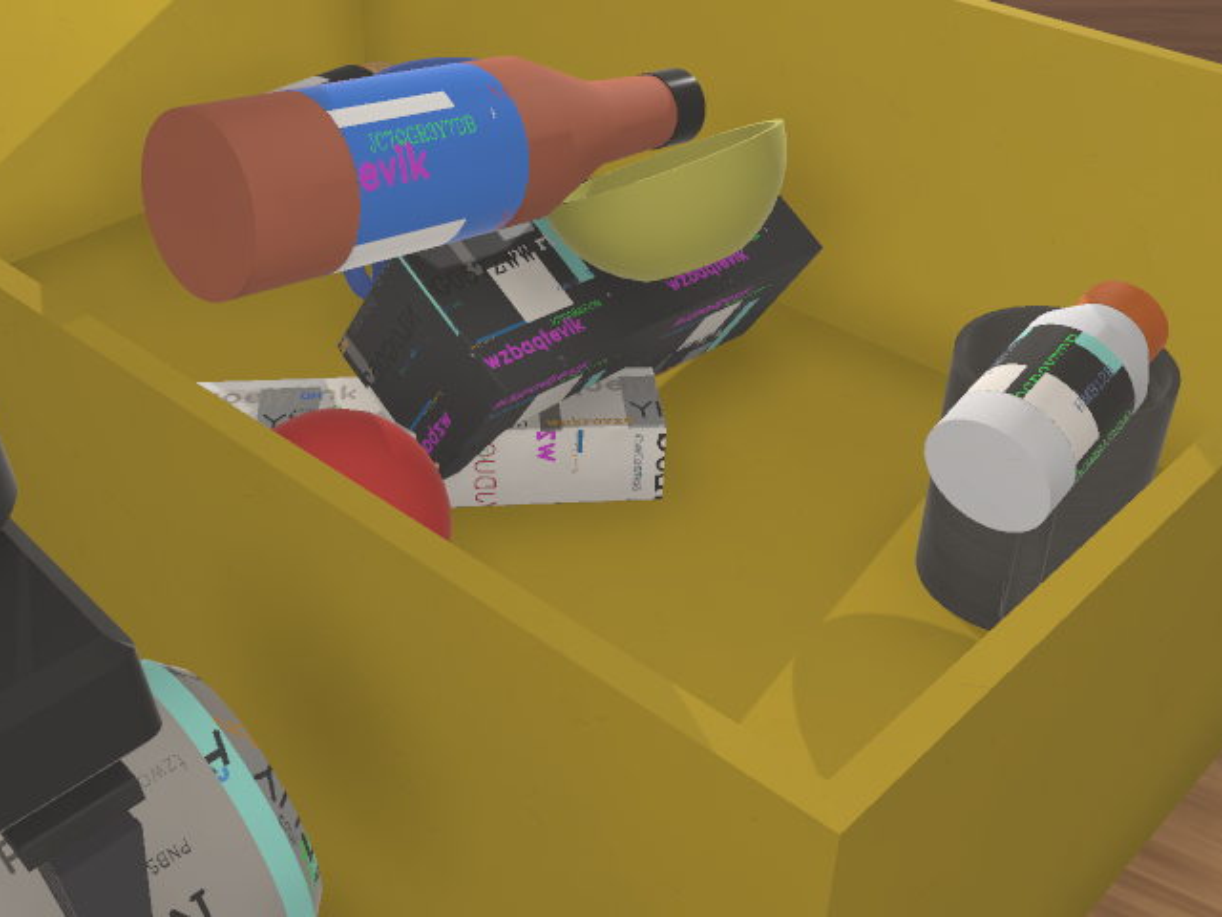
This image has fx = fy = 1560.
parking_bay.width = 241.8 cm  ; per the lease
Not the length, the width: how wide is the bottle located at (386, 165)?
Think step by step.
Depth: about 51.8 cm
Edge pixels: (411, 72), (439, 245)
Size in the image = sqrt((439 - 411)^2 + (245 - 72)^2) = 175 px
Real size = depth * size in the image / focal length = 51.8 * 175 / 1560 = 5.8 cm
